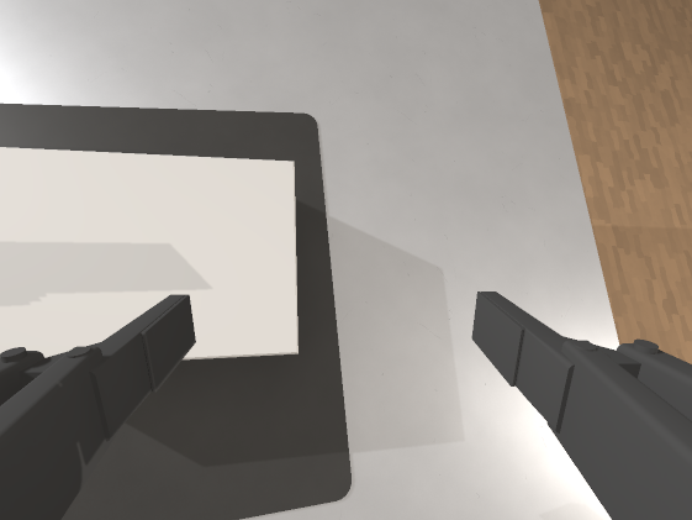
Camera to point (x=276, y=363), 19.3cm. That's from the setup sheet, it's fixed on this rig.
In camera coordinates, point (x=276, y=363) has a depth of 19.3cm.
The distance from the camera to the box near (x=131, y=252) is 15.3cm.
